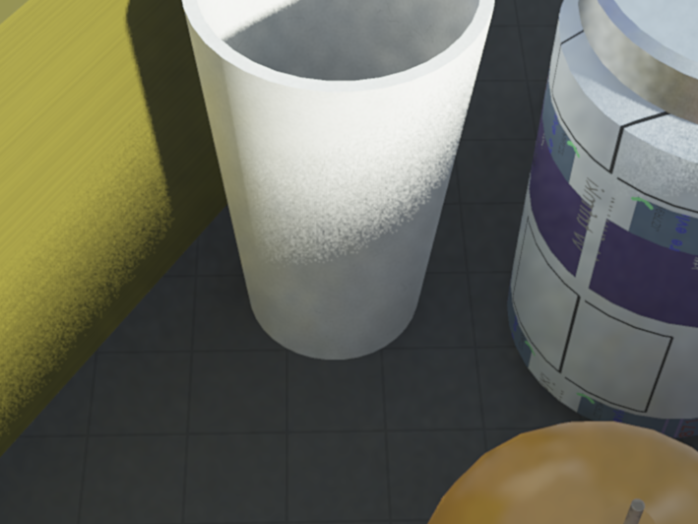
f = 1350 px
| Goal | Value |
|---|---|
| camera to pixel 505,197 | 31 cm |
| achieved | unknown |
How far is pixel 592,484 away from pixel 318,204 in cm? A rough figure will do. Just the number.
9
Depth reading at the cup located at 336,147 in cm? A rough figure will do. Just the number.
28
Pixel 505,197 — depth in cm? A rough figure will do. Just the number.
40
